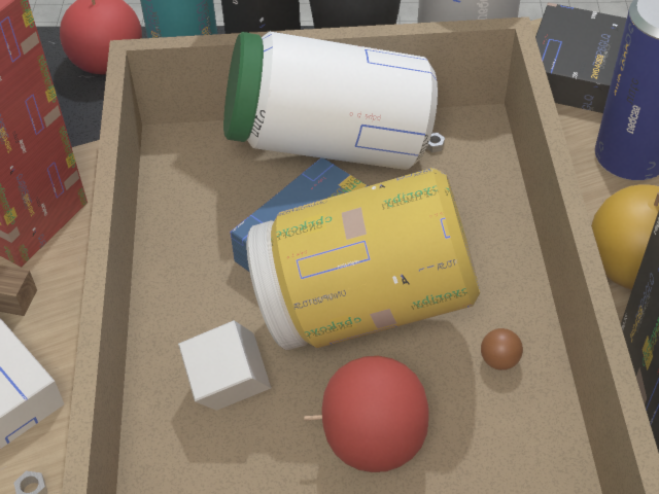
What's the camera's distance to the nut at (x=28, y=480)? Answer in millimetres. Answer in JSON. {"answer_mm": 604}
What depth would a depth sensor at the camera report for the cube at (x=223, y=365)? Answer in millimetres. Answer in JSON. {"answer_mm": 602}
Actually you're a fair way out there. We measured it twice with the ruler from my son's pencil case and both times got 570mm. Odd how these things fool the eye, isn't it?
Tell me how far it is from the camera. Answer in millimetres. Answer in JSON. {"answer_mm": 570}
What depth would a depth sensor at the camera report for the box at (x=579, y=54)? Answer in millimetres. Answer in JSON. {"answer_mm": 753}
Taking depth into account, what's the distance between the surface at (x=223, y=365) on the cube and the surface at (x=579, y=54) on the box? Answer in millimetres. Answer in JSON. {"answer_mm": 362}
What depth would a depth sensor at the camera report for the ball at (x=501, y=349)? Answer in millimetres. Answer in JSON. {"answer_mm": 596}
